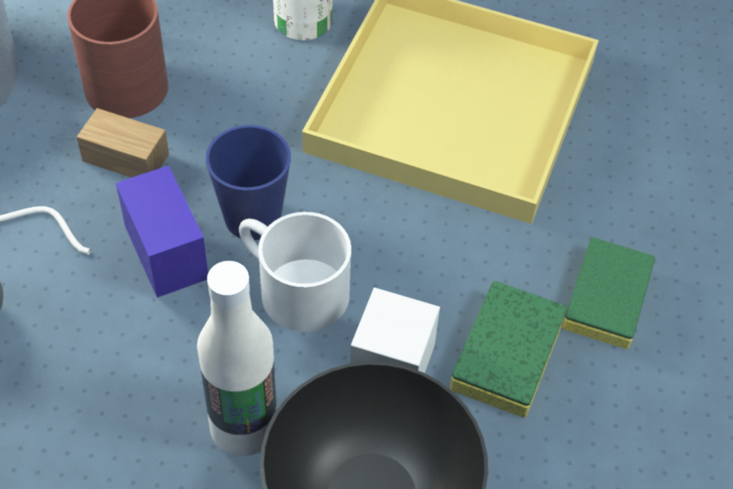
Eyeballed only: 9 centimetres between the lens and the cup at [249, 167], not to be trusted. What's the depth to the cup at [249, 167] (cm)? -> The depth is 120.3 cm.
